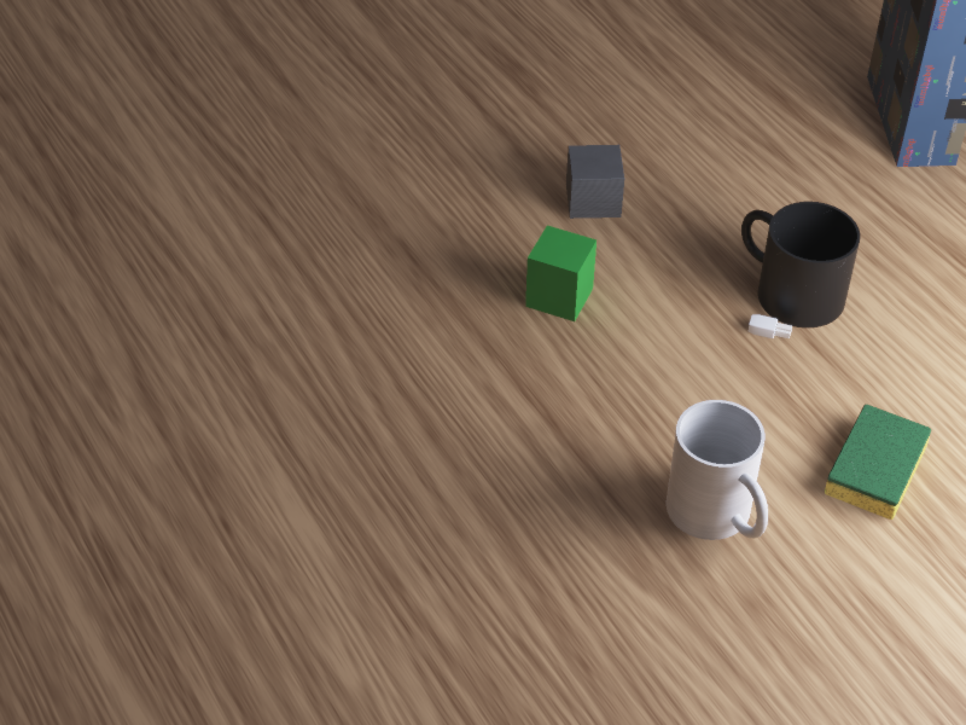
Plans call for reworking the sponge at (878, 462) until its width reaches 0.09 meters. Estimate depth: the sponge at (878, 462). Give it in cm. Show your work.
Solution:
Actual size ≈ 6.6 cm
Opposite edges: (844, 445), (912, 476)
Apparent size = √((912 - 844)² + (476 - 445)²) = 75 px
Focal length ≈ 1730 px
Distance from the camera = focal length · actual size / apparent size = 1730 · 6.6 / 75 = 152.2 cm
